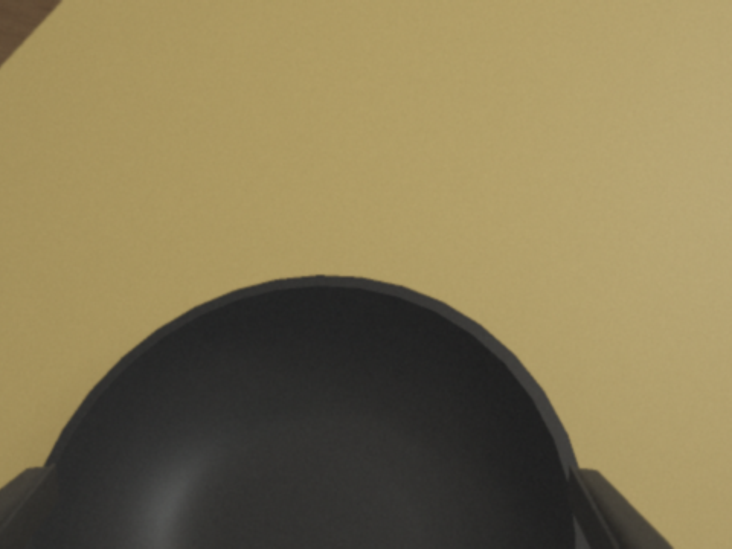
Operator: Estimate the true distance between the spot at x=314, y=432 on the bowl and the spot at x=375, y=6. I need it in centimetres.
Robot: Just about 15.1 centimetres.
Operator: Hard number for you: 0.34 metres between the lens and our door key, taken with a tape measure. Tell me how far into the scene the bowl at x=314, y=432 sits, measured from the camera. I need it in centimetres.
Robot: Somewhere near 21.2 centimetres.
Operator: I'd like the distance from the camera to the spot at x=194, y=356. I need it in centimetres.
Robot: Somewhere near 20.8 centimetres.
